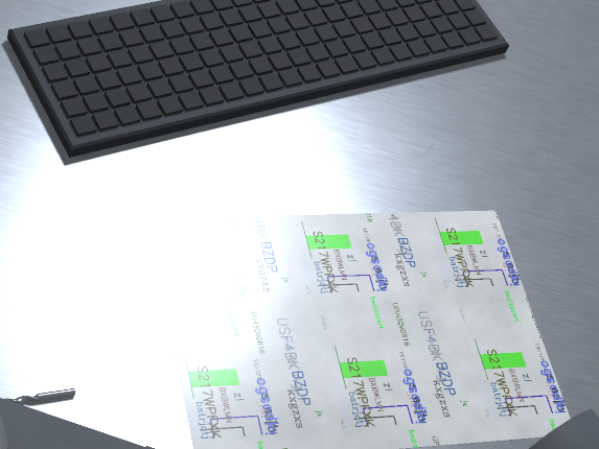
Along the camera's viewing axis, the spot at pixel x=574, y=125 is 130.3 cm out.
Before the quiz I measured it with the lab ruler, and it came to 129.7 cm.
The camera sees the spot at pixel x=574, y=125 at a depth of 129.7 cm.
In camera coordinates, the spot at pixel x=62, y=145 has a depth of 113.2 cm.
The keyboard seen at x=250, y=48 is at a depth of 122.4 cm.
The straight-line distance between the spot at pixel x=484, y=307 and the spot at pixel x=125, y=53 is 35.5 cm.
